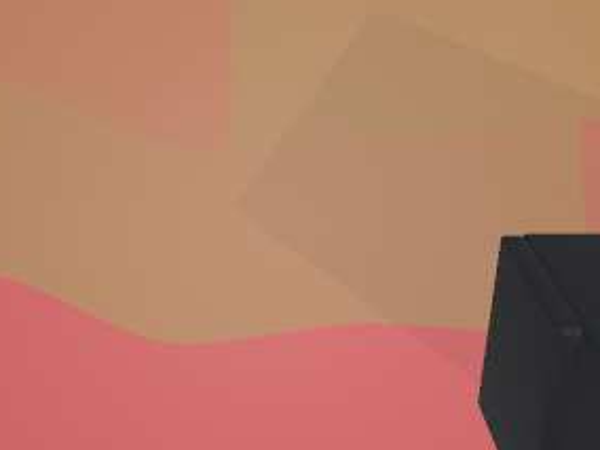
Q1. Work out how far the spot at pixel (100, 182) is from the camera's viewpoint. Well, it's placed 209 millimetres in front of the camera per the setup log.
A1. 209 millimetres, going by the figure you gave.

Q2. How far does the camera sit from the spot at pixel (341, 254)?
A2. The depth is 214 millimetres.

